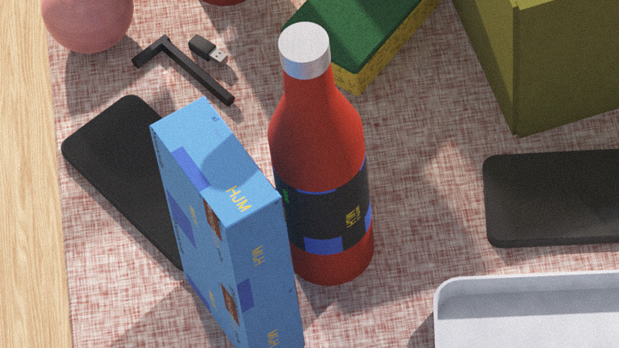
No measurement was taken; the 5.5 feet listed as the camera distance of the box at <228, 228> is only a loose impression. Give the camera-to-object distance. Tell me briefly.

About 4.2 feet.

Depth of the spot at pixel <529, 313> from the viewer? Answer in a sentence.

It's roughly 4.7 feet from the lens.

